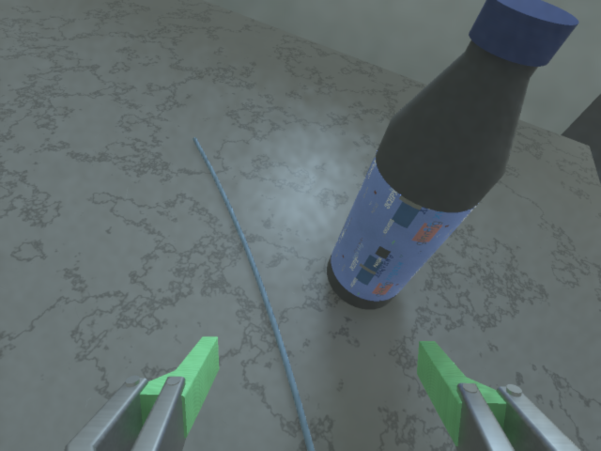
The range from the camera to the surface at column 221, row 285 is 224 millimeters.
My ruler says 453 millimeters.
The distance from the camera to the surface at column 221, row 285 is 453 millimeters.
